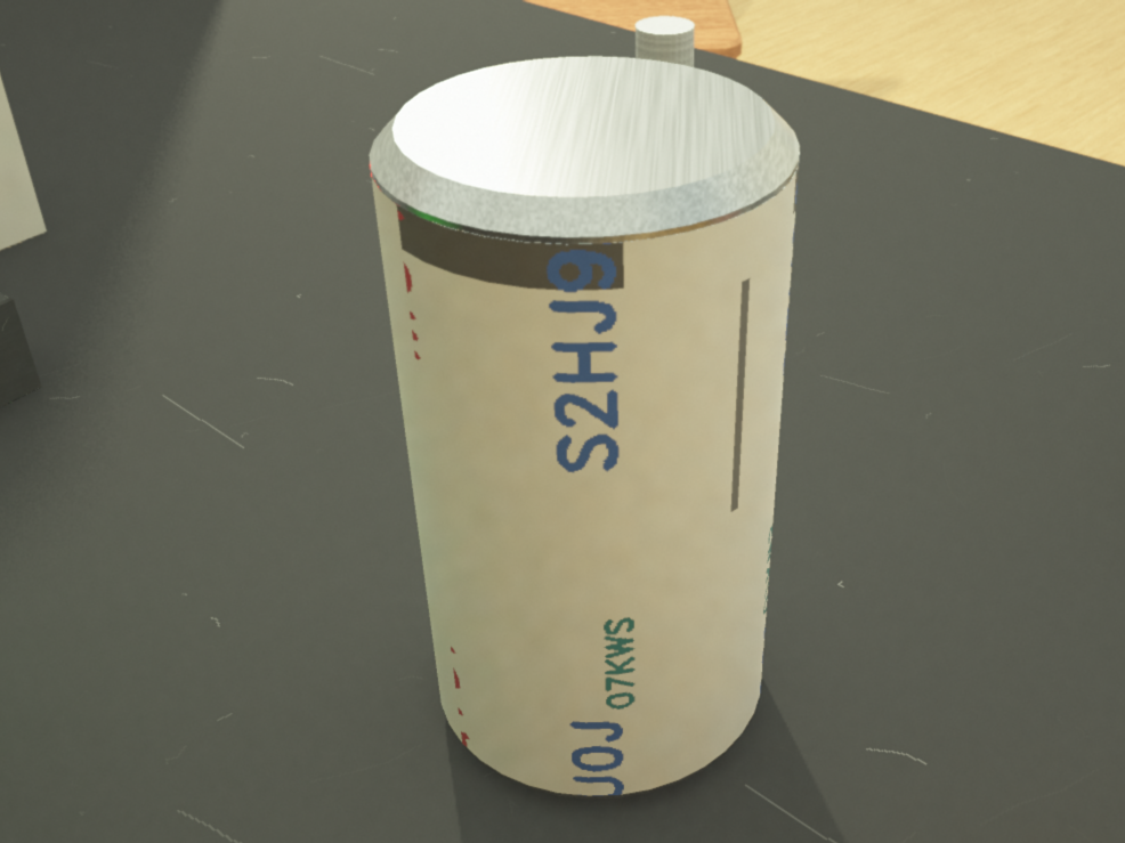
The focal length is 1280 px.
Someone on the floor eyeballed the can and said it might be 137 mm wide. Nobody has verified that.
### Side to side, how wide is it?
~61 mm.

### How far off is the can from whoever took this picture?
~186 mm.

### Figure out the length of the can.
~132 mm.

